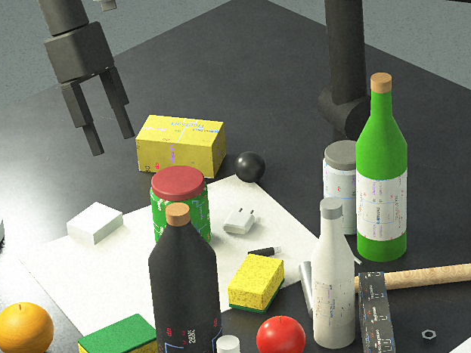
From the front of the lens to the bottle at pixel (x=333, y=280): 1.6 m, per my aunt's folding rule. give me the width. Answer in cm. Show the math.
Distance = 160.0 cm (given)
Endpoints: (312, 273), (354, 272)
Size in pixels = sqrt((354 - 312)^2 + (273 - 272)^2) = 42 px
Focal length: about 1600 px
Actual size = distance * size in pixels / focal length = 160.0 * 42 / 1600 = 4.2 cm
